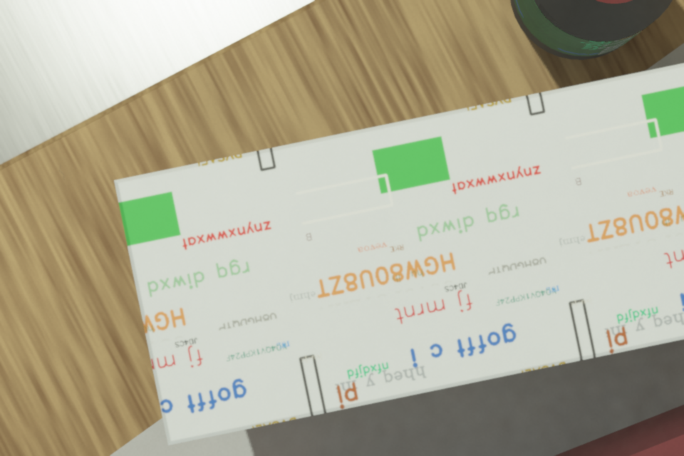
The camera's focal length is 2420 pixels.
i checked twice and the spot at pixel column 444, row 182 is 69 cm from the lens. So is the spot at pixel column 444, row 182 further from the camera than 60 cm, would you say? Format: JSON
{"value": true}
